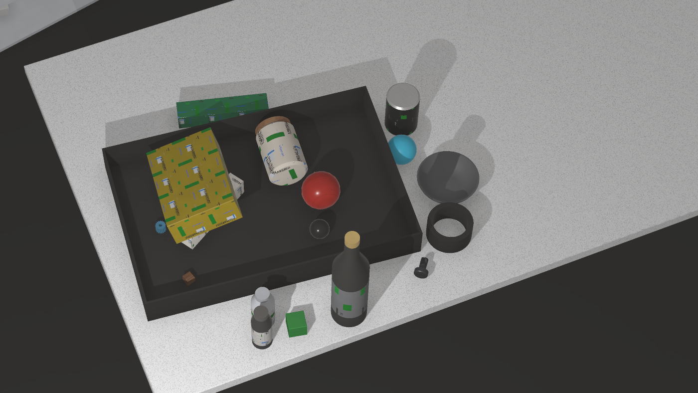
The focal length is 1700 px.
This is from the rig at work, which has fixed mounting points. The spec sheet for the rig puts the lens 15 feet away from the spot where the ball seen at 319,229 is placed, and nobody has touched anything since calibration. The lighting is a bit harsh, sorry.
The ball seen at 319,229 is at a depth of 15 feet.
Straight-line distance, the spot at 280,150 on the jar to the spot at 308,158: 0.5 feet.
